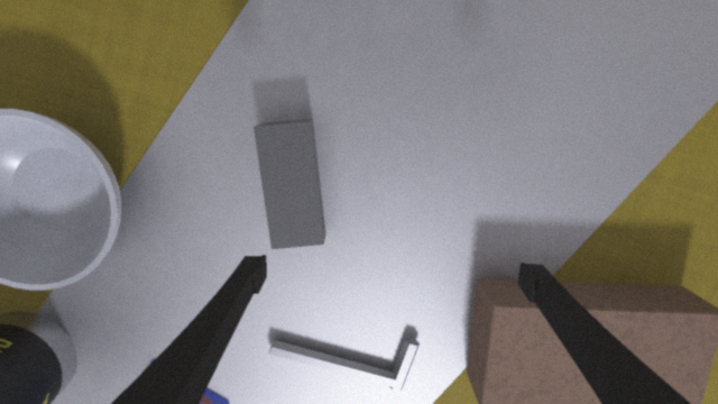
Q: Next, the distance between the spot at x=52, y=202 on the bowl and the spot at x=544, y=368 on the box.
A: 10.9 inches
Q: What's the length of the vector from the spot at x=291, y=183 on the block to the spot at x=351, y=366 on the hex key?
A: 4.6 inches
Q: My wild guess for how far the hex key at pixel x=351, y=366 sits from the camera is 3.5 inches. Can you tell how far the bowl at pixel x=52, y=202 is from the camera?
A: 10 inches
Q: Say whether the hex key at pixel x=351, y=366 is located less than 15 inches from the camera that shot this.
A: Yes
